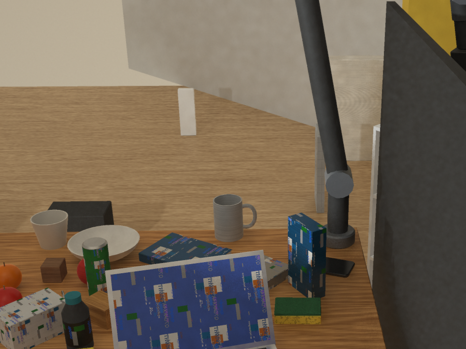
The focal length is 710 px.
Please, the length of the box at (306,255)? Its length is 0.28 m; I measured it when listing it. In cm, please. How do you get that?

True size = 28.0 cm (from the question)
No estimate is needed, so the answer is 28.0 cm.
